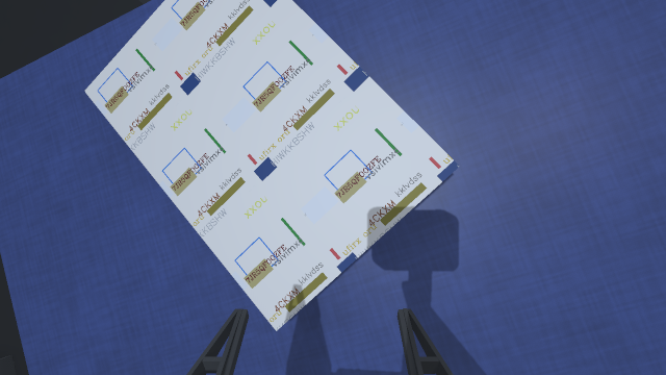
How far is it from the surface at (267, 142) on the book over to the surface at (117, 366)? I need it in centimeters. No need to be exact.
24
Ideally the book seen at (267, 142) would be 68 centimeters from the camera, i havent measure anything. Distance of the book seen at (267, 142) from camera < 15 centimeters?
Nope
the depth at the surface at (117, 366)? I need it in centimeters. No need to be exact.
27
